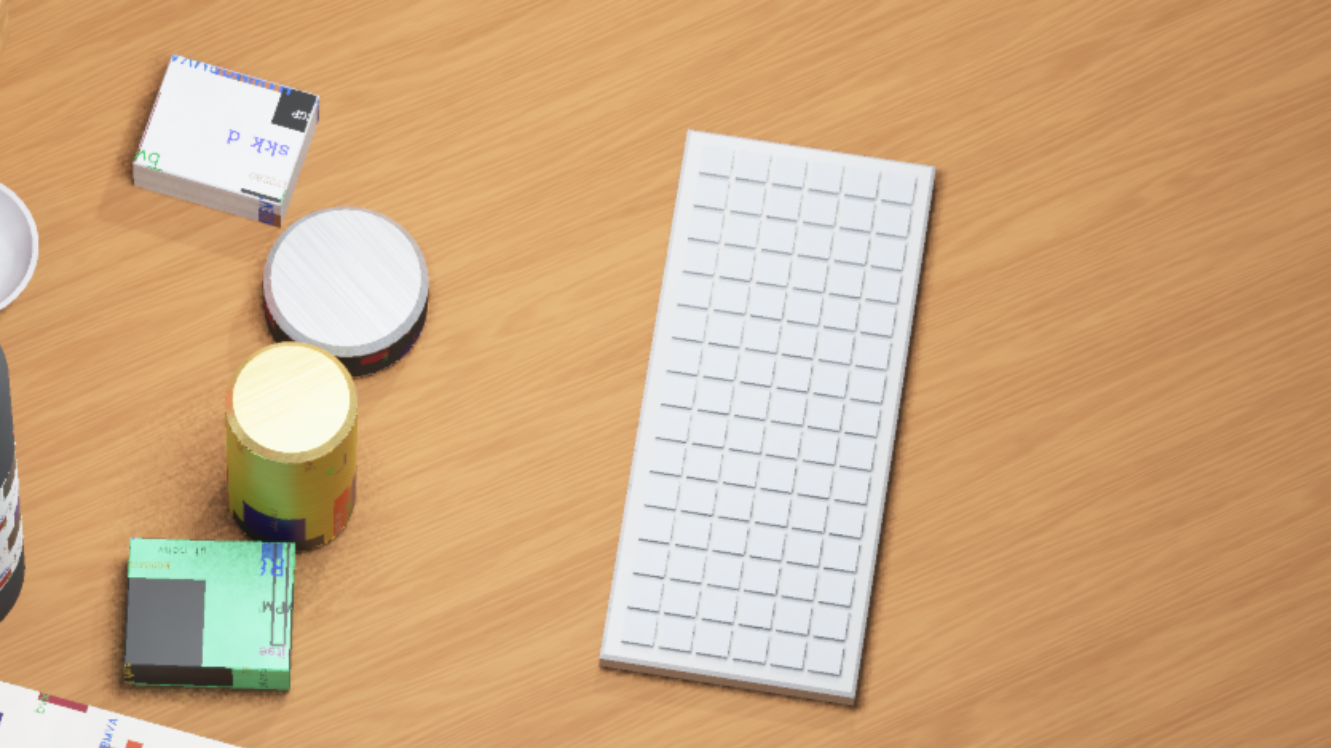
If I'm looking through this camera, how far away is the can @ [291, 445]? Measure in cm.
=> 385 centimeters
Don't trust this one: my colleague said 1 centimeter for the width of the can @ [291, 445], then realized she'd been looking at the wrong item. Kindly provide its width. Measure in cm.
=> 6 centimeters
